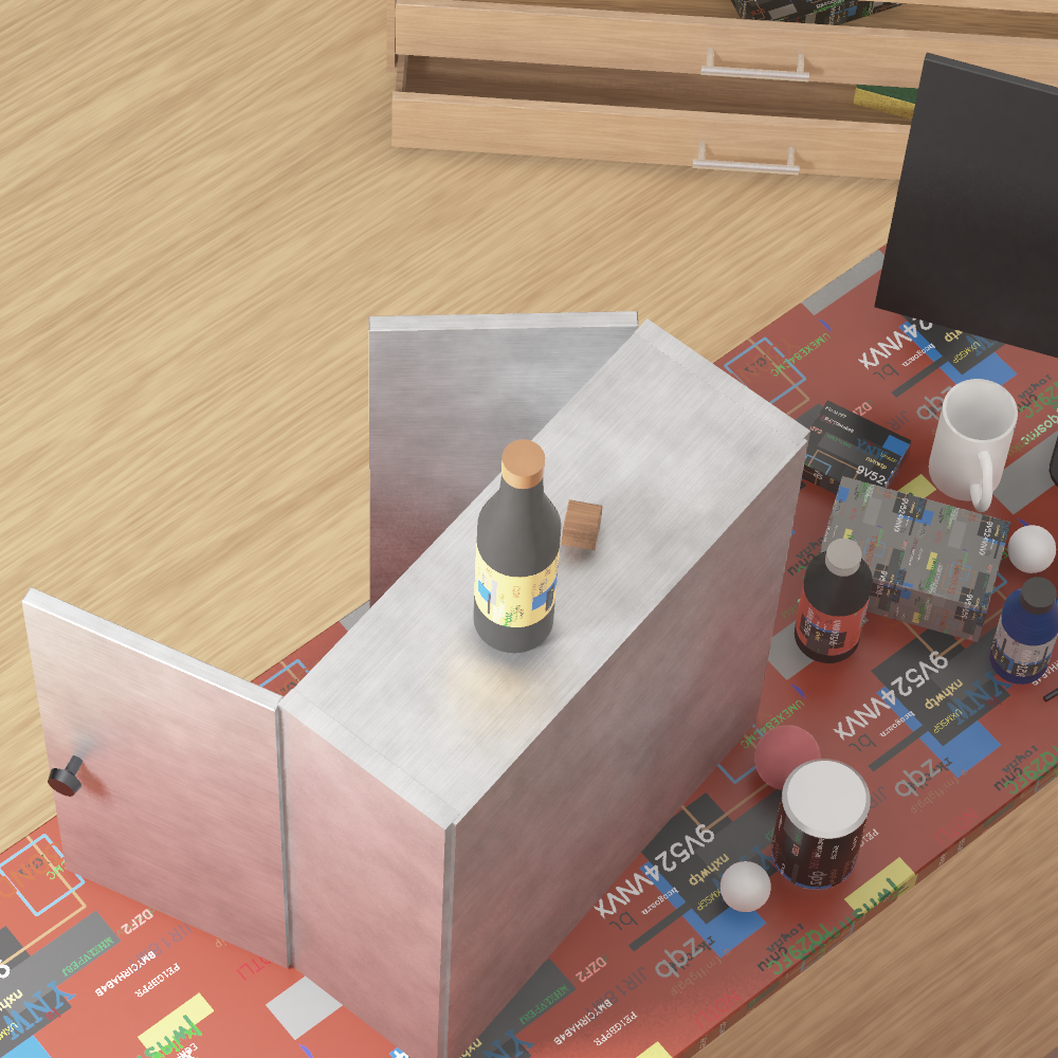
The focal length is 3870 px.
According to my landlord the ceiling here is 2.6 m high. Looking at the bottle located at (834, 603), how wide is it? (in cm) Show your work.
Distance from the camera ≈ 333.9 cm
Edges: (801, 593), (867, 607)
Span in pixels = √((867 - 801)² + (607 - 593)²) = 67 px
Actual span = distance from the camera × span in pixels / focal length = 333.9 × 67 / 3870 = 5.8 cm
